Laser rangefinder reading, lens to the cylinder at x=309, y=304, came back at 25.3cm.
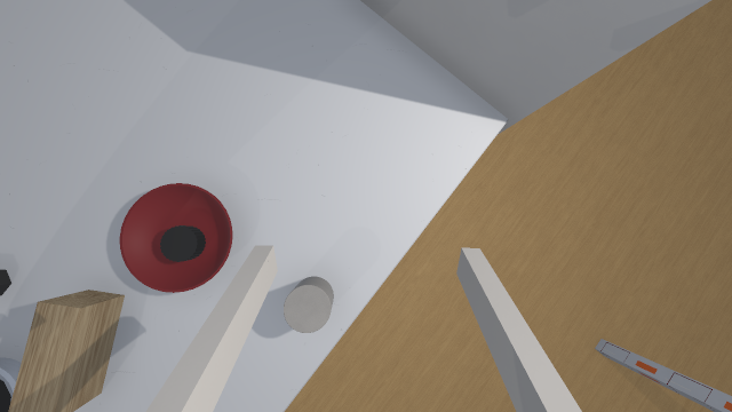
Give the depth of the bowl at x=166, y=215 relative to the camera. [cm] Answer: 29.1
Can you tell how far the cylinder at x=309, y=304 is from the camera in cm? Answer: 25.3
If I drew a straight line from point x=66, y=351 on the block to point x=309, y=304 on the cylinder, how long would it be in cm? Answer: 20.8
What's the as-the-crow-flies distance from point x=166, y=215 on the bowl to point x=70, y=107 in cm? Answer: 16
